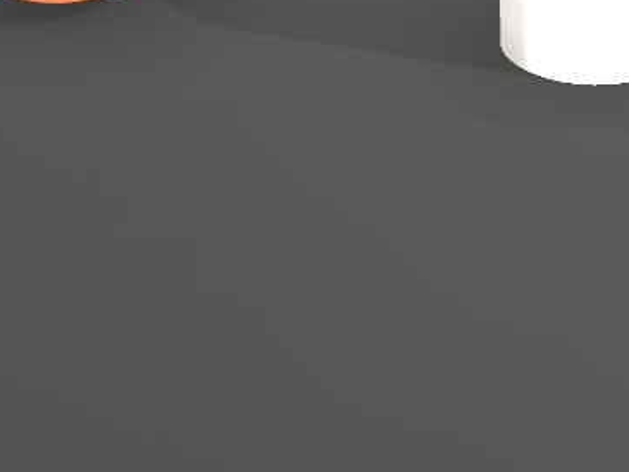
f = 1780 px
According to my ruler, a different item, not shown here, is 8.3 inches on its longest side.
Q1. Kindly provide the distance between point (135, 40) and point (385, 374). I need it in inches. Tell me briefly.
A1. roughly 4.6 inches

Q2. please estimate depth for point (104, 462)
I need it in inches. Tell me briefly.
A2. Looks like 20.9 inches.

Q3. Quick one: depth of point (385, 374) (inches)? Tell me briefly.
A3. Approximately 20 inches.

